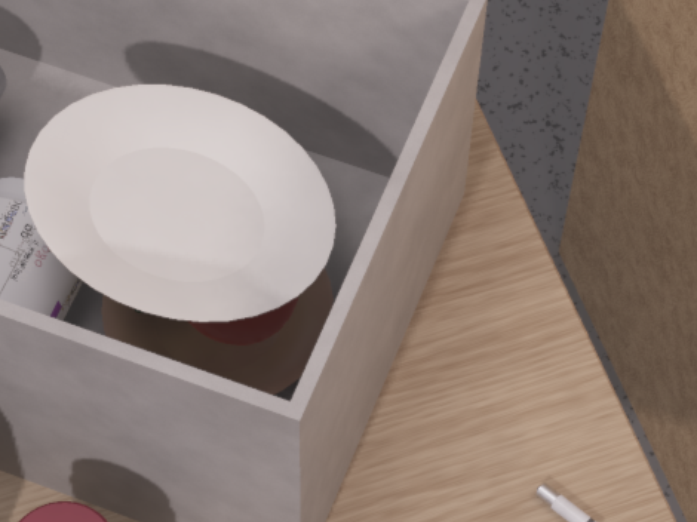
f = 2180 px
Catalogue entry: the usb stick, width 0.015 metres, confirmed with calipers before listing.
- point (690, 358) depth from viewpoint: 2.02 metres
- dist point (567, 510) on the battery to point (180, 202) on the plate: 0.3 metres
